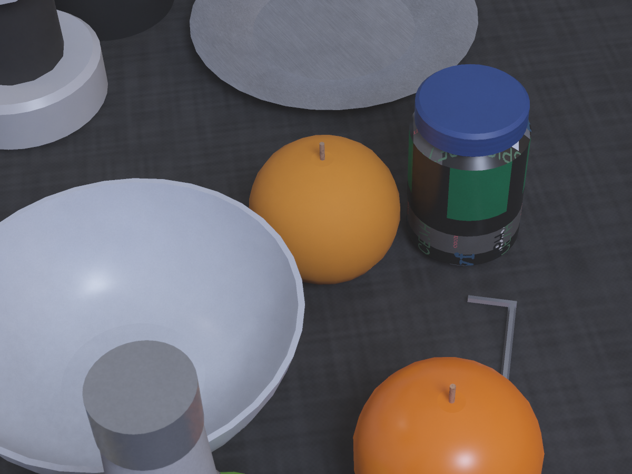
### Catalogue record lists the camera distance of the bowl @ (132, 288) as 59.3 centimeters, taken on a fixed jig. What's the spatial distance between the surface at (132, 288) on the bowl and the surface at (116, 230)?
3 centimeters

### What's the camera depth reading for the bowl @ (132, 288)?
59.3 centimeters

